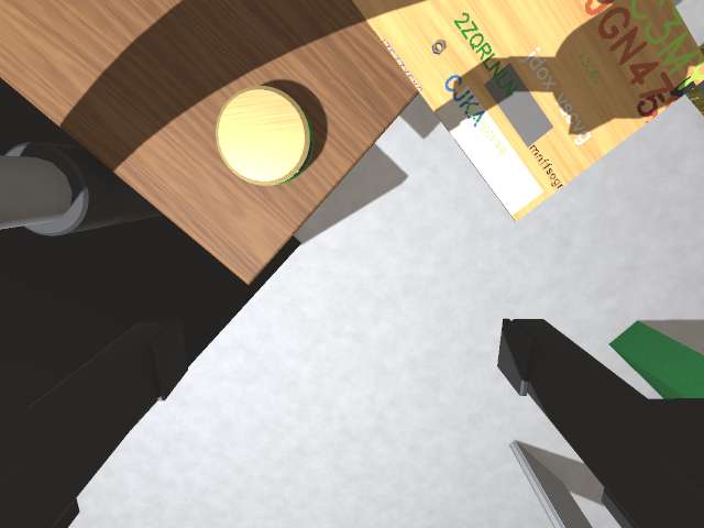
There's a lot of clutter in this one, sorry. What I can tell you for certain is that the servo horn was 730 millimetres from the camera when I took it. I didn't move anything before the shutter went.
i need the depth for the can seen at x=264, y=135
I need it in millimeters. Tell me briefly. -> About 320 millimetres.
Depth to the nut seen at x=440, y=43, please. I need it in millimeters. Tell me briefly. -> Close to 324 millimetres.
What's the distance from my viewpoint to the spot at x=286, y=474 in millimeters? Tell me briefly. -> 1531 millimetres or so.
